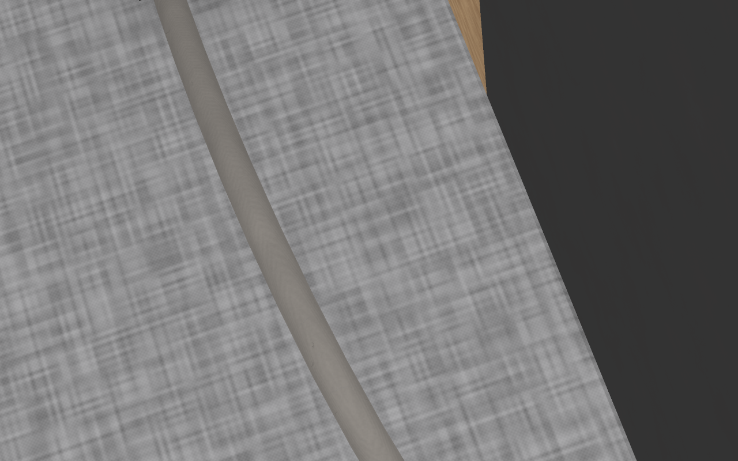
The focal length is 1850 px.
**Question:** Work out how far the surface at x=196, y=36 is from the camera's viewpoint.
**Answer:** 691 mm

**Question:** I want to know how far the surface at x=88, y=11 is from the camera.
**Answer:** 950 mm

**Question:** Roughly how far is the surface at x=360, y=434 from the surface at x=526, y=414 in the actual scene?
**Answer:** 272 mm

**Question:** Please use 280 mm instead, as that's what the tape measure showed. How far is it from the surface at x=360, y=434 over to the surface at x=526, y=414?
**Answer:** 280 mm

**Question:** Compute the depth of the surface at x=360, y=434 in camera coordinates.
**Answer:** 600 mm

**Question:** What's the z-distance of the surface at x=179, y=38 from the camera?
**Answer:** 709 mm

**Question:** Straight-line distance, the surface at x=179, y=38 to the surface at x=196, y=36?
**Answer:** 7 mm

